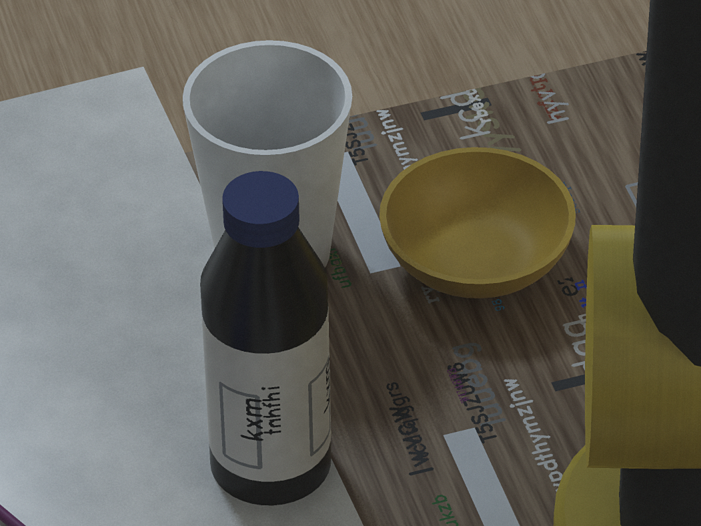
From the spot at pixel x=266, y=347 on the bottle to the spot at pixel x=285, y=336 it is 1 cm.
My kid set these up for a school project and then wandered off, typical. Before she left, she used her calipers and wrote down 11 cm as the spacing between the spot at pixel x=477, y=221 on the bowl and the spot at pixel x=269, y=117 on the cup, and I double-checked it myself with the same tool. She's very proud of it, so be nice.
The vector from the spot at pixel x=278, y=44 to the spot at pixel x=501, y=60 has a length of 114 cm.
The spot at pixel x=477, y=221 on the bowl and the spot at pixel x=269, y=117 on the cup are 11 cm apart.
